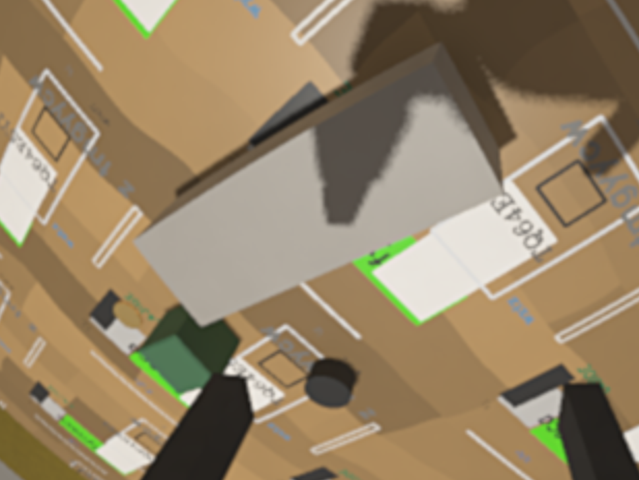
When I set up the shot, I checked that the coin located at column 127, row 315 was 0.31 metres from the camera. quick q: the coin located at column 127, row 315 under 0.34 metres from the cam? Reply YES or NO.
YES

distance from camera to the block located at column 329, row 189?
roughly 0.177 metres

